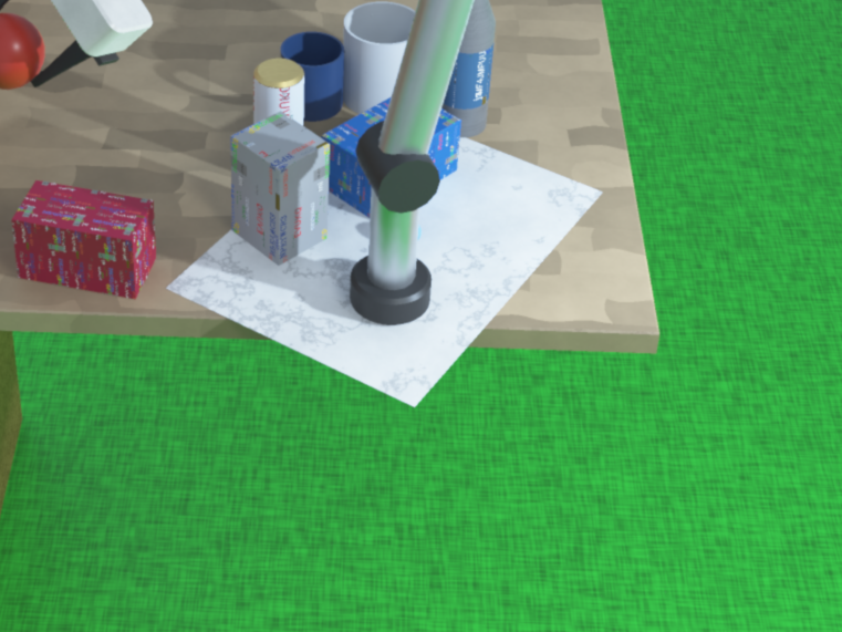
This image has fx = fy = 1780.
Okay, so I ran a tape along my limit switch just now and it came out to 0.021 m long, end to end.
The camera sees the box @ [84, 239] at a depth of 1.75 m.
